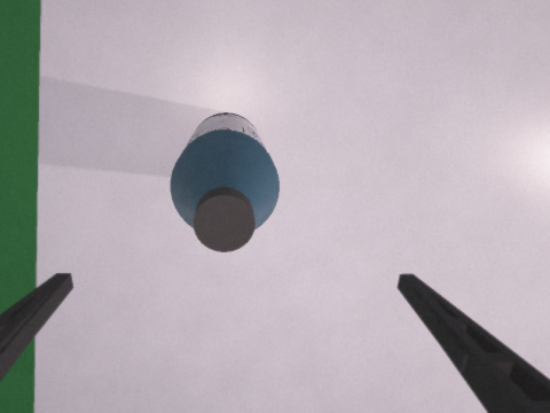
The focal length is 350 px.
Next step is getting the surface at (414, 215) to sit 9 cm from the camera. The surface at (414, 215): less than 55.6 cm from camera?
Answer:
yes
